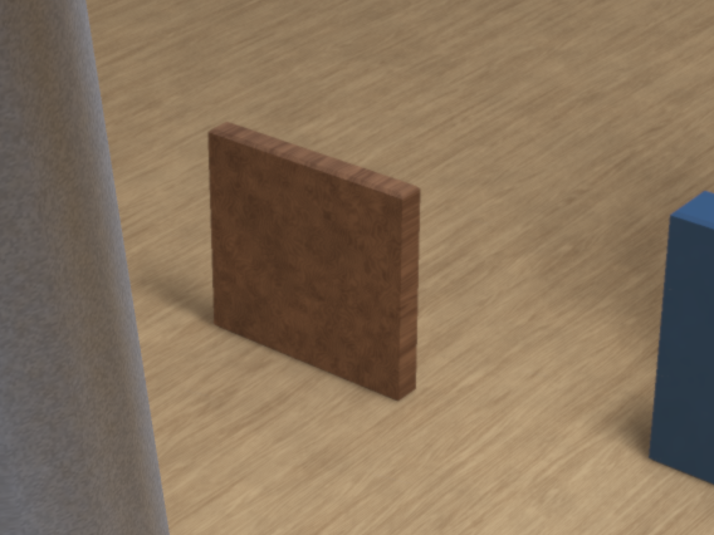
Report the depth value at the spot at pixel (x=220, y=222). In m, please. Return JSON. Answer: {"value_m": 2.273}
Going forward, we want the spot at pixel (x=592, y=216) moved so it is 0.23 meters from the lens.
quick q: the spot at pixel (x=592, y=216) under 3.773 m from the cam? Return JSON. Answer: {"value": true}
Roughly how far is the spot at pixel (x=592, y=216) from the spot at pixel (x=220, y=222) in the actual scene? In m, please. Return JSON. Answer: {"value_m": 0.558}
